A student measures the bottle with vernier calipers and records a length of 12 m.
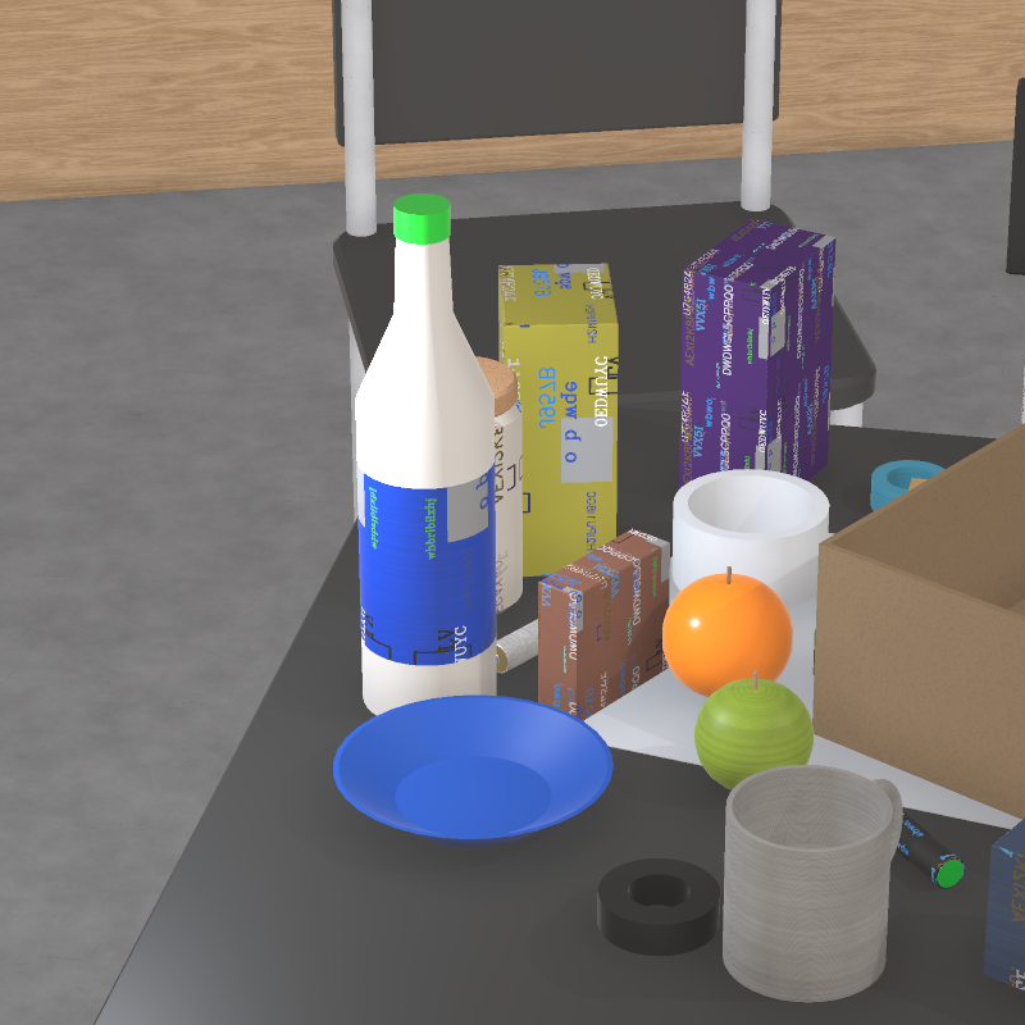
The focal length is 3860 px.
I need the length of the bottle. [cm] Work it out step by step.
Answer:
12 m can't be right, so I'll go by the picture.
Depth ≈ 210.7 cm
Opposite edges: (420, 193), (431, 697)
Apparent span = √((431 - 420)² + (697 - 193)²) = 504 px
True span = depth · apparent span / focal length = 210.7 · 504 / 3860 = 27.5 cm
